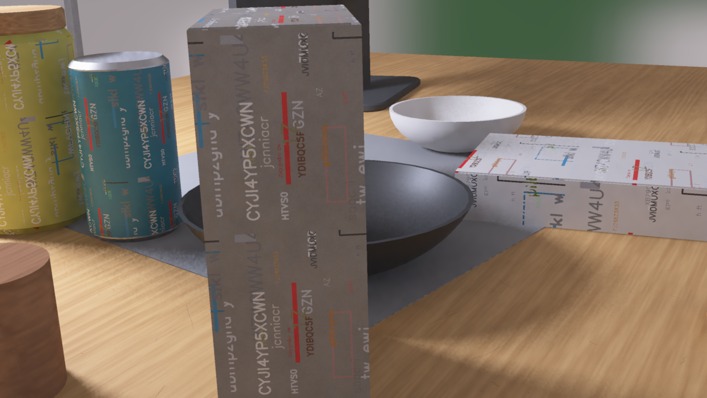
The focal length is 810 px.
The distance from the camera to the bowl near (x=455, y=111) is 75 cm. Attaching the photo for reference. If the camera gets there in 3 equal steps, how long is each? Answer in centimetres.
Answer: 25 cm
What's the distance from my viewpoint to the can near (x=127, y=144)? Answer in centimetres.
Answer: 47.2 cm
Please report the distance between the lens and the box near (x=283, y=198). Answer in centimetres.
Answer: 26.5 cm
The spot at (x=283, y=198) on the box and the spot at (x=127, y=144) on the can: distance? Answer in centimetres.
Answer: 23.6 cm
